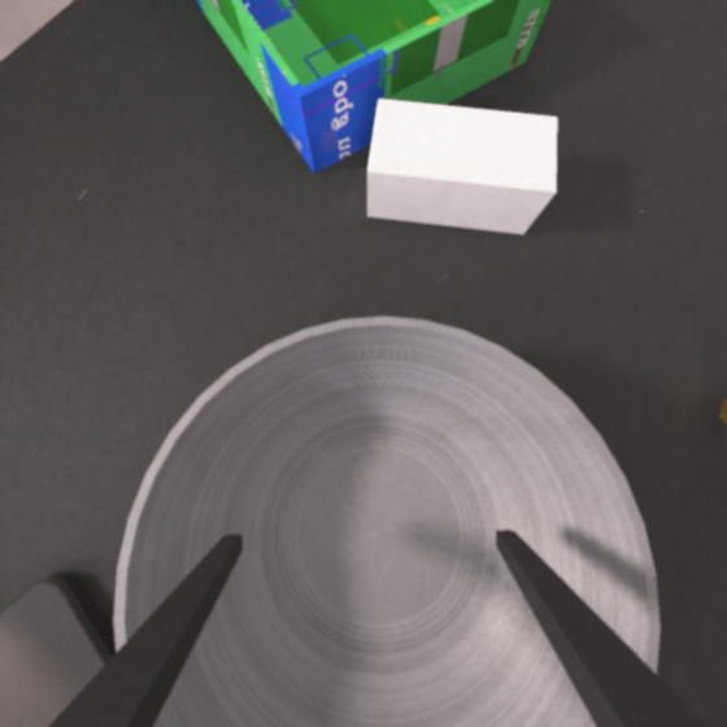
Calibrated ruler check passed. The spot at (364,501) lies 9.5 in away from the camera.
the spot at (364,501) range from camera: 9.5 in.
